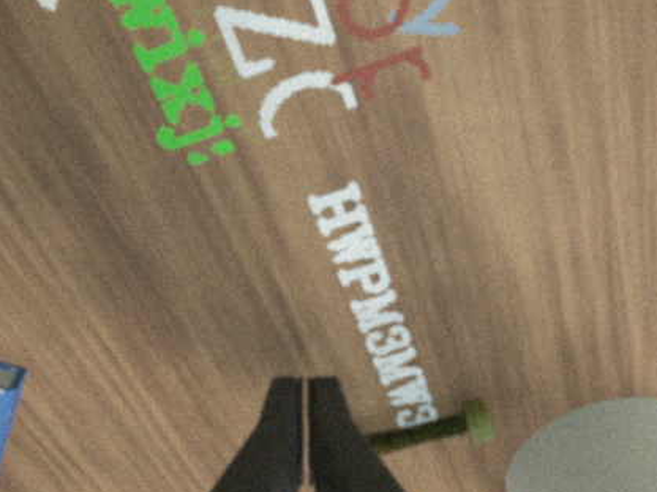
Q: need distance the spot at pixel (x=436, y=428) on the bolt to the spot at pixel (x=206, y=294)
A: ~8.1 cm
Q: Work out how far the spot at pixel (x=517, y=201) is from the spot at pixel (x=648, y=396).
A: ~8.9 cm
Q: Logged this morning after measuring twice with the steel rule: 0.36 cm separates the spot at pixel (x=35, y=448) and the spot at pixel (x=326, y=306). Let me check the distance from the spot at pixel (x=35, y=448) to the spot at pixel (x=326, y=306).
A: It looks closer to 10.6 cm, so I'd double-check that 0.36 cm.
